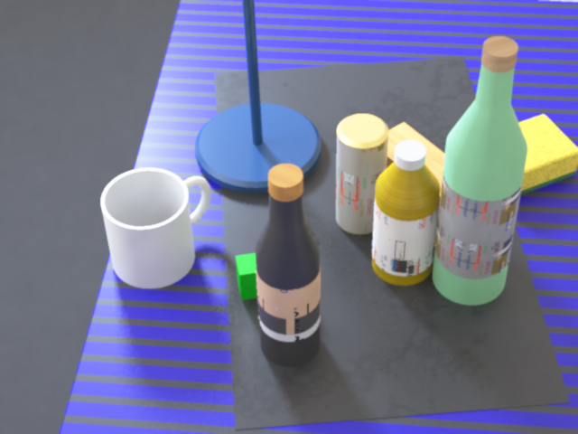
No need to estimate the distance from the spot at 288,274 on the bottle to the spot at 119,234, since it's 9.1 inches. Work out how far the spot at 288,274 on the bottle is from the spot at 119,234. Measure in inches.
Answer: 9.1
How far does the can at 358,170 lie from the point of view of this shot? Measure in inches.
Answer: 50.4
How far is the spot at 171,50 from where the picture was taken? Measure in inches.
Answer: 63.7
